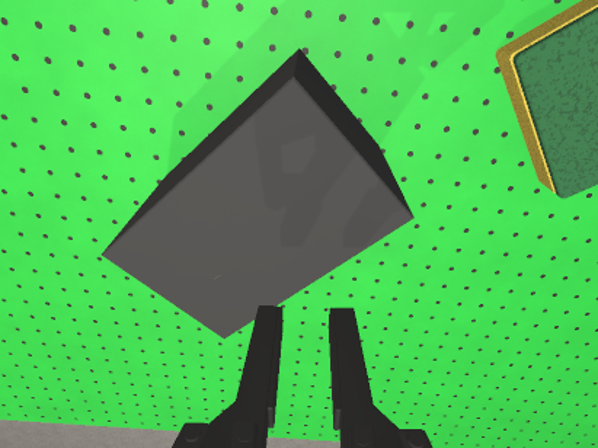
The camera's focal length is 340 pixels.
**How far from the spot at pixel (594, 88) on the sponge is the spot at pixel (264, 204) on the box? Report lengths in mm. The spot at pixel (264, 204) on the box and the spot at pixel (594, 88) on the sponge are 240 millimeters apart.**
240 millimeters

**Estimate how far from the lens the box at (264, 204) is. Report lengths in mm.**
193 millimeters

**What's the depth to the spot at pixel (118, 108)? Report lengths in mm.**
279 millimeters

